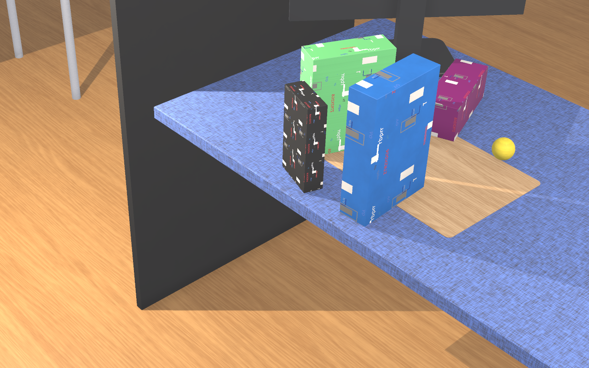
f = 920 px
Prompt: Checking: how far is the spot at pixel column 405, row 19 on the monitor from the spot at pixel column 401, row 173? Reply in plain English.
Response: The straight-line distance between the spot at pixel column 405, row 19 on the monitor and the spot at pixel column 401, row 173 is 0.52 meters.

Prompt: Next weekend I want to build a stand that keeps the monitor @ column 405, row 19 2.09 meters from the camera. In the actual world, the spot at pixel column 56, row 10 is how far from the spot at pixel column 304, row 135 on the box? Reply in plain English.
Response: Straight-line distance, the spot at pixel column 304, row 135 on the box to the spot at pixel column 56, row 10: 2.34 meters.

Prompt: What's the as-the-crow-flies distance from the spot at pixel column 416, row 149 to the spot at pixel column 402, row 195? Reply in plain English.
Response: Straight-line distance, the spot at pixel column 416, row 149 to the spot at pixel column 402, row 195: 0.09 meters.

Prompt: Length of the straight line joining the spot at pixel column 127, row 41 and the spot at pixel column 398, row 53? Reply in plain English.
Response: The straight-line distance between the spot at pixel column 127, row 41 and the spot at pixel column 398, row 53 is 0.58 meters.

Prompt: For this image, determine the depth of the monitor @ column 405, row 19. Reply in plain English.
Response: The z-distance from the camera to the monitor @ column 405, row 19 is 1.94 meters.

